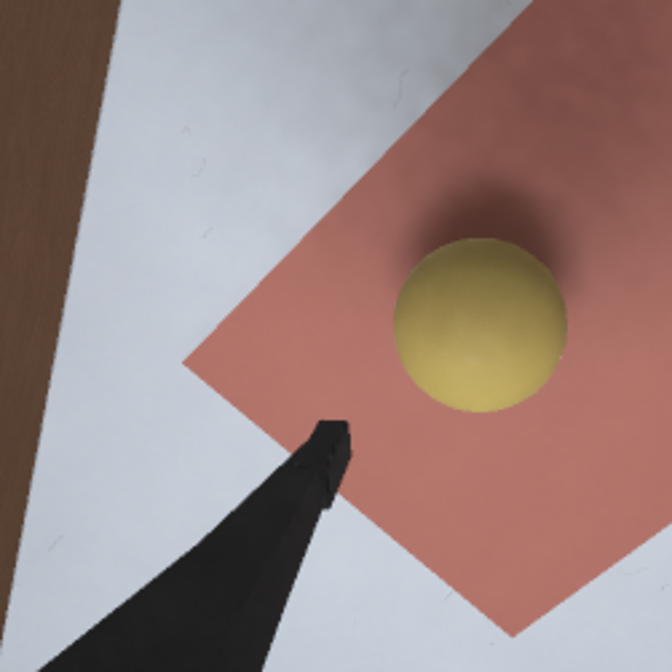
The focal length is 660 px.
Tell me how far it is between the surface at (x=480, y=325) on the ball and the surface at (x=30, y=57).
126 cm
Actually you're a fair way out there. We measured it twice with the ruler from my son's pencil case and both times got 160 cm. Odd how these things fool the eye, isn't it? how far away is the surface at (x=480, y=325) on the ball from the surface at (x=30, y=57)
160 cm
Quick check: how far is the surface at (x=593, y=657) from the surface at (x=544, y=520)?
12 cm
